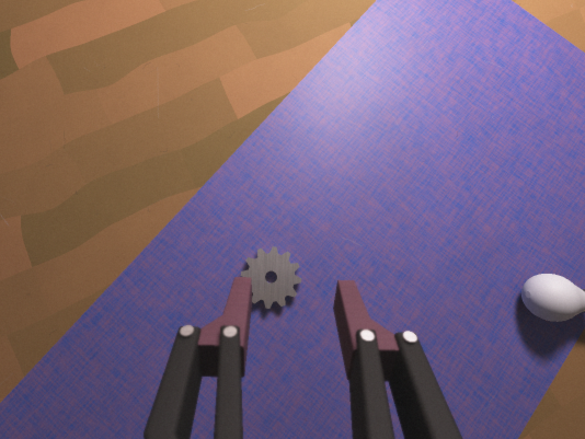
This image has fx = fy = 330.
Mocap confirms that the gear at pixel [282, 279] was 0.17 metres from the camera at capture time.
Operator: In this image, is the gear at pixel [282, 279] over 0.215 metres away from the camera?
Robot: No
